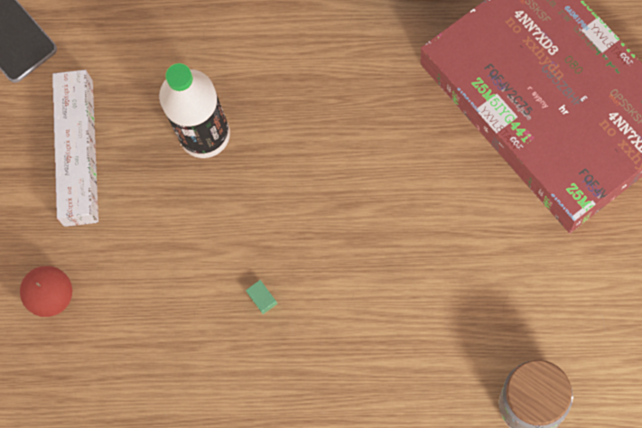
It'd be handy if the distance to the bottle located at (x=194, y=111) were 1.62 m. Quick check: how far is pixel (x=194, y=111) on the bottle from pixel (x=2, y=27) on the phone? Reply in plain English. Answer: About 0.37 m apart.
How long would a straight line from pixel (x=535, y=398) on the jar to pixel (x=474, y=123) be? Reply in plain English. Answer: I get 0.38 m.
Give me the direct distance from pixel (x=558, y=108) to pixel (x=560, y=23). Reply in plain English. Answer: That's roughly 0.12 m.
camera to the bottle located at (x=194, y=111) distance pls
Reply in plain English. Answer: The depth is 1.48 m.
